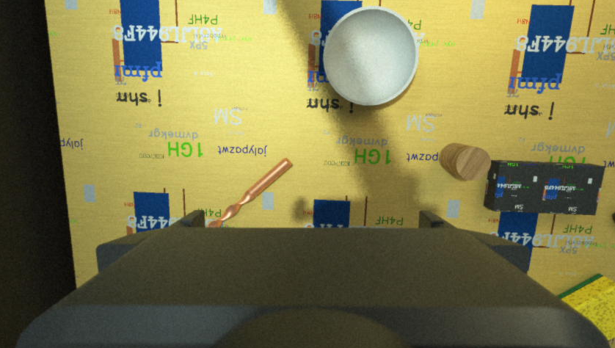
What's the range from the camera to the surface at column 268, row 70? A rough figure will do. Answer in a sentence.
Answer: I'd estimate 37 centimeters.
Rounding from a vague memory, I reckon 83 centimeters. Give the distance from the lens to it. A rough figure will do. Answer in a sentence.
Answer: The camera is 37 centimeters from the surface at column 268, row 70.
